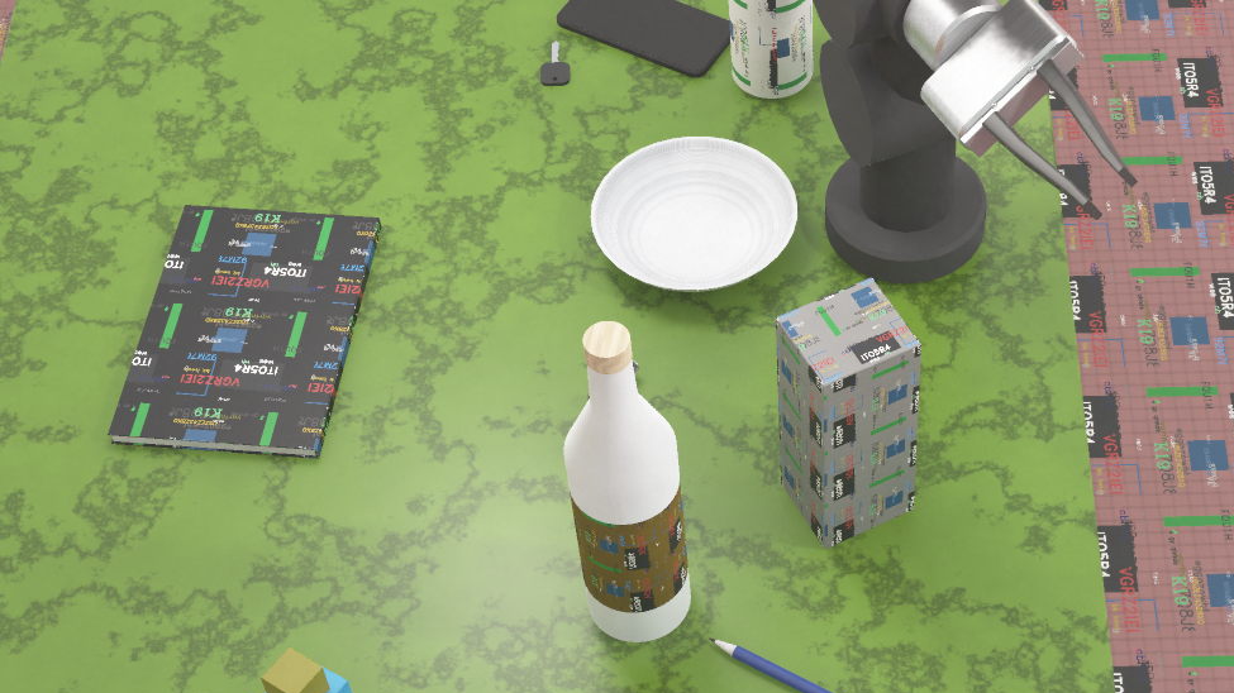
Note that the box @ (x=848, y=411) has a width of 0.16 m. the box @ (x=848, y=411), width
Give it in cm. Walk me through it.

Real size ≈ 16.0 cm (your figure)
Answer: 16.0 cm
